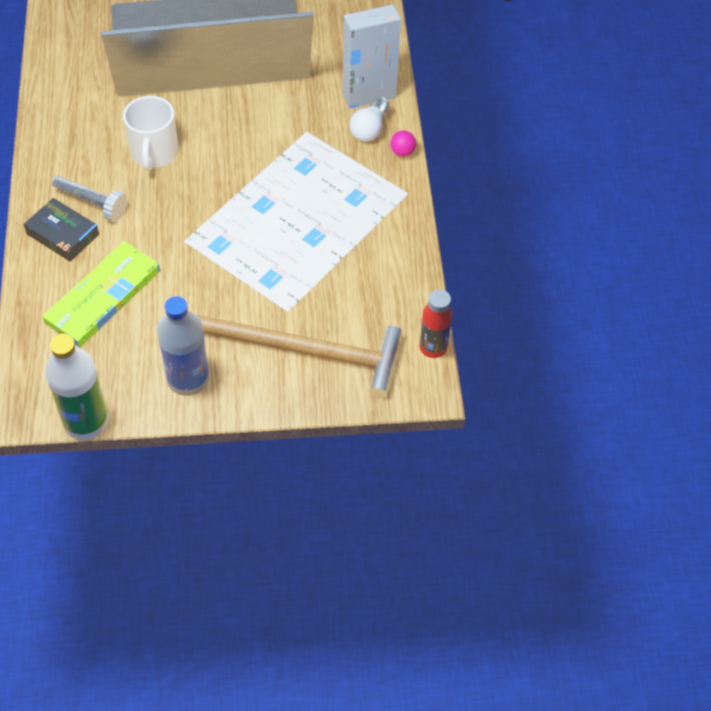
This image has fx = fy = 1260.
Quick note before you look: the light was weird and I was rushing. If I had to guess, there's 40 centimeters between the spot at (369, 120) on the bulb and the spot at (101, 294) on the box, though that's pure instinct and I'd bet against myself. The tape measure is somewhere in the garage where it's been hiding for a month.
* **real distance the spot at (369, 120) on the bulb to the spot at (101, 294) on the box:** 52 centimeters
